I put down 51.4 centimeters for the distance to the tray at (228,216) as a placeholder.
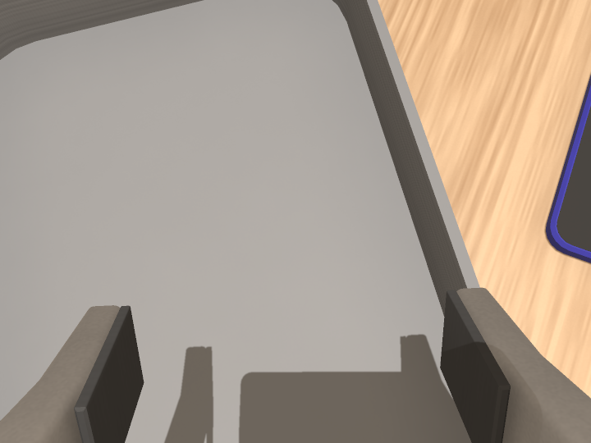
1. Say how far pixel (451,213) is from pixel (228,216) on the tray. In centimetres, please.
That's roughly 9.6 centimeters.
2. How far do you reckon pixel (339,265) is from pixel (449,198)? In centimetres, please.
Roughly 5.7 centimeters.
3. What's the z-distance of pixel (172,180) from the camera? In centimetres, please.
Roughly 24.9 centimeters.
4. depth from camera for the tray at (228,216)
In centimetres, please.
It's about 24.3 centimeters away.
